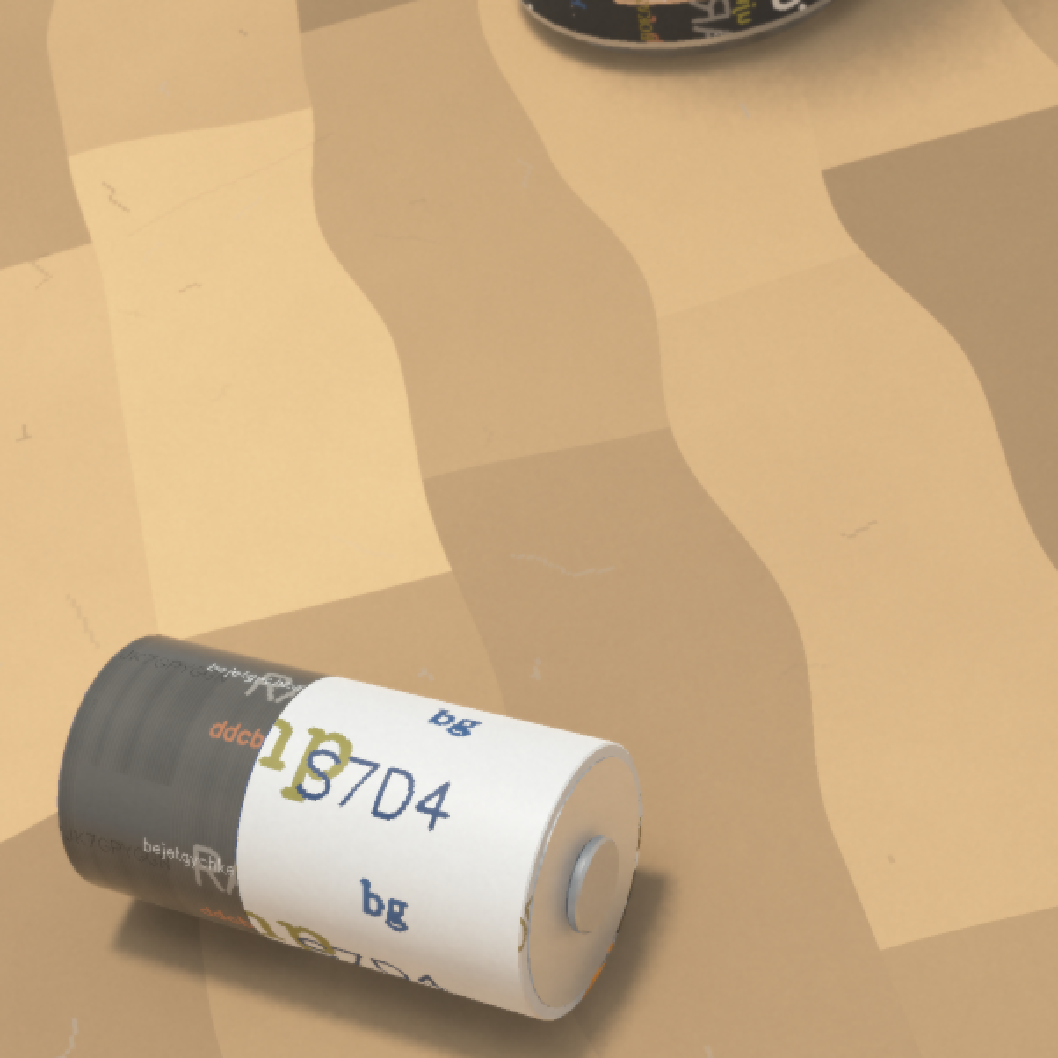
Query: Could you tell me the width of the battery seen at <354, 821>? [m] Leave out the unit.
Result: 0.025
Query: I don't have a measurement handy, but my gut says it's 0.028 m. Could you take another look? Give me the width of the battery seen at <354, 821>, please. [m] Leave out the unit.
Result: 0.025
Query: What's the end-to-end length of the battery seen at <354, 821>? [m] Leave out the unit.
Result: 0.055
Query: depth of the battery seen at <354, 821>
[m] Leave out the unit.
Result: 0.222
